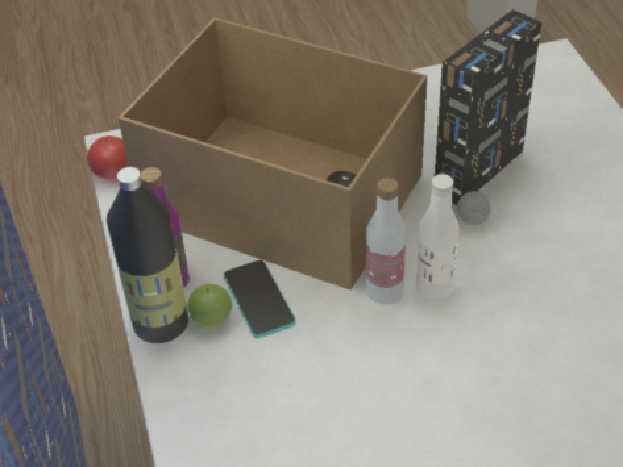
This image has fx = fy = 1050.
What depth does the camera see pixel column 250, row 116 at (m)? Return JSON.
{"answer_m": 1.95}
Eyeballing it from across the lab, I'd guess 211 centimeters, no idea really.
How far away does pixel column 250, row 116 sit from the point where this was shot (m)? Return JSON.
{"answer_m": 1.95}
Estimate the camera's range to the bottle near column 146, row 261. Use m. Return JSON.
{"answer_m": 1.48}
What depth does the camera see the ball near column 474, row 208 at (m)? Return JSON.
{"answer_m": 1.72}
